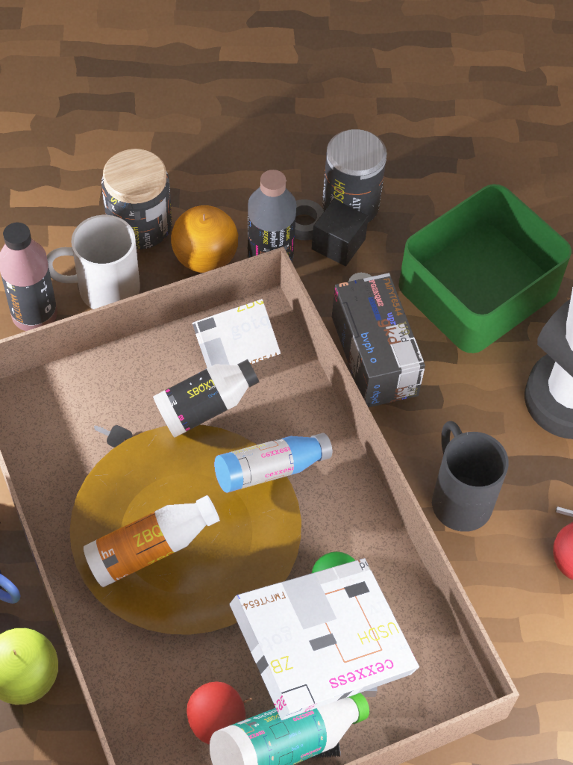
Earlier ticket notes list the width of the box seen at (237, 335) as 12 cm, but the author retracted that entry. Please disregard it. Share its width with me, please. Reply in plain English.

My estimate is 6 cm.

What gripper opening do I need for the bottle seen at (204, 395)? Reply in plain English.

I'd estimate 5 cm.

